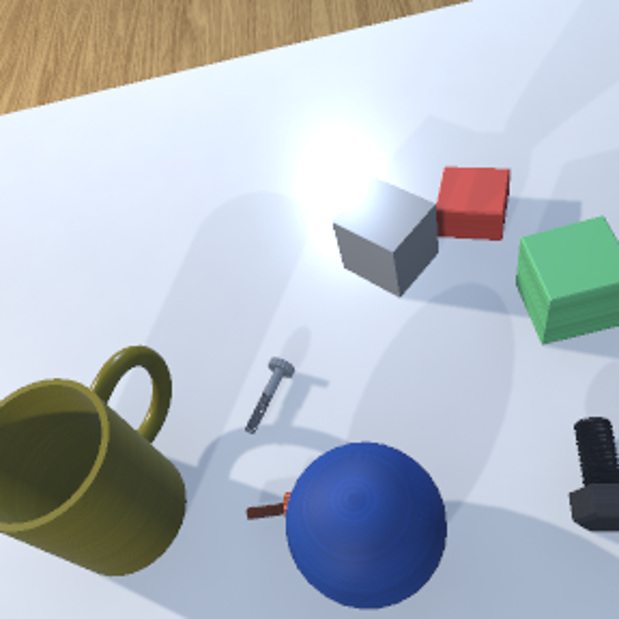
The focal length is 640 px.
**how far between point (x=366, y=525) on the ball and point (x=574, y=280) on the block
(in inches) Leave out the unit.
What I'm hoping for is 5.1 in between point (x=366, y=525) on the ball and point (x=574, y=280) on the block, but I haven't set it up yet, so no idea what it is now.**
6

